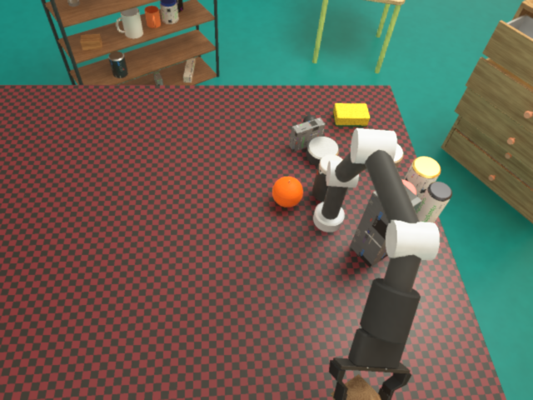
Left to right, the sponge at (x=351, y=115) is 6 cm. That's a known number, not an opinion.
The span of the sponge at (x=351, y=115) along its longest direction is 9 cm.
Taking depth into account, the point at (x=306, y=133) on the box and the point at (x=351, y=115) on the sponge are 15 cm apart.
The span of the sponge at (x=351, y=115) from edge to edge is 6 cm.
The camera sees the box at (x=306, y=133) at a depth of 102 cm.
